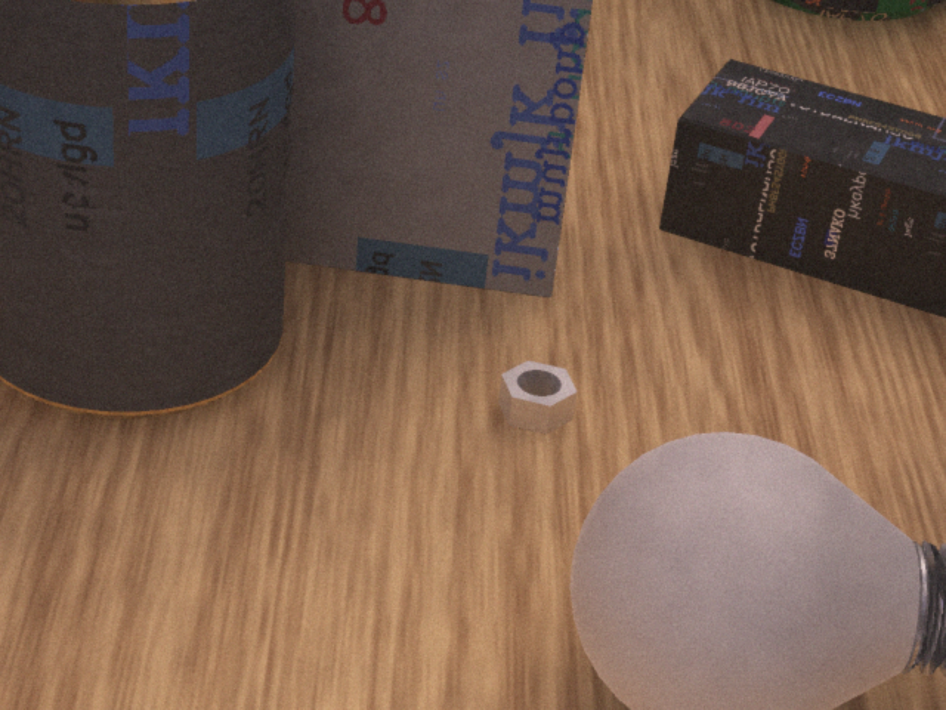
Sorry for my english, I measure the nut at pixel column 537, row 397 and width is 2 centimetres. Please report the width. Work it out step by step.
Actual size = 2.0 cm (given)
Answer: 2.0 cm
